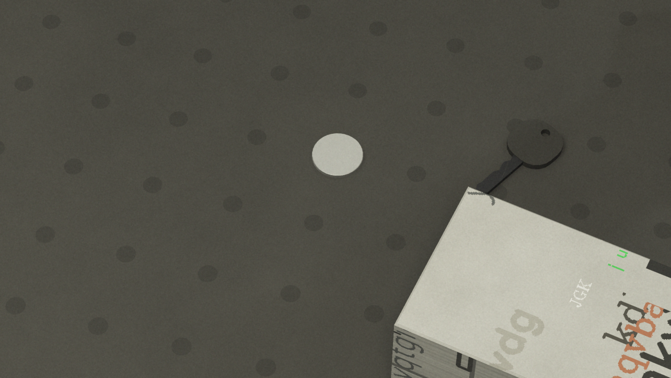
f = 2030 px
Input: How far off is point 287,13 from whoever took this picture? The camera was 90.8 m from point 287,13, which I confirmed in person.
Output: Roughly 90.8 cm. The 90.8 m figure must have the wrong number or unit.
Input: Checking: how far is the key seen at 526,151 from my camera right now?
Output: 86.3 cm.
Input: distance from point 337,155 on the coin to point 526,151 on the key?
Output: 8 cm.
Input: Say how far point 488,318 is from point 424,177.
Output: 12.8 cm.
